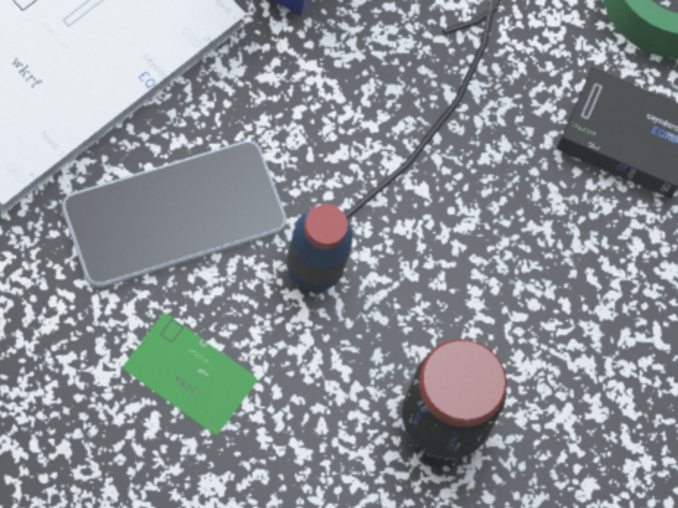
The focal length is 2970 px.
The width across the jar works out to 0.06 m.
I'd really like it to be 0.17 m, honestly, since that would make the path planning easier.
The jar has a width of 0.06 m.
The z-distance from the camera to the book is 2.27 m.
